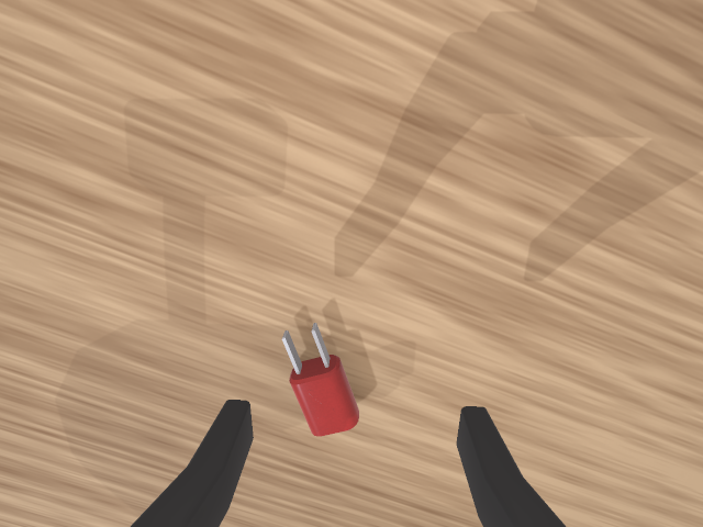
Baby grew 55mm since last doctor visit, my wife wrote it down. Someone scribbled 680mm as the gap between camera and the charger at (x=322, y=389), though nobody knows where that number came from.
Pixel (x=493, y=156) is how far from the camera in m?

In camera coordinates, pixel (x=493, y=156) has a depth of 0.137m.

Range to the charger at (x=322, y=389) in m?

The range from the camera to the charger at (x=322, y=389) is 0.155m.

